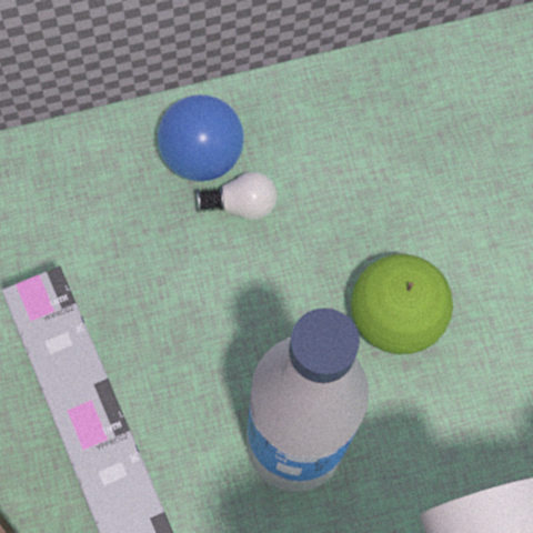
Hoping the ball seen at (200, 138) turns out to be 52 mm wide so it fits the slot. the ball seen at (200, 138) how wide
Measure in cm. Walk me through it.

Depth ≈ 75.5 cm
Endpoints: (170, 107), (231, 168)
Apparent size = √((231 − 170)² + (168 − 107)²) = 86 px
Focal length ≈ 1170 px
Actual size = depth × apparent size ÷ focal length = 75.5 × 86 ÷ 1170 = 5.5 cm
